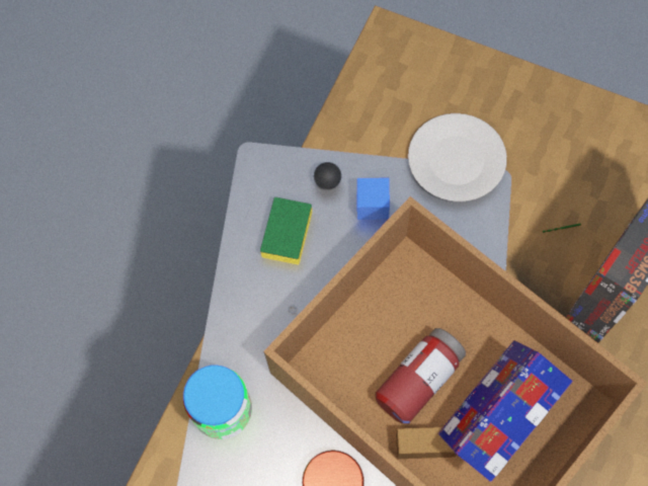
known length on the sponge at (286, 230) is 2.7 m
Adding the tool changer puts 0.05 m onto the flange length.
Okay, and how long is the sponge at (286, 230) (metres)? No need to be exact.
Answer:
That 2.7 m doesn't fit this picture. I'd estimate 0.1 m.
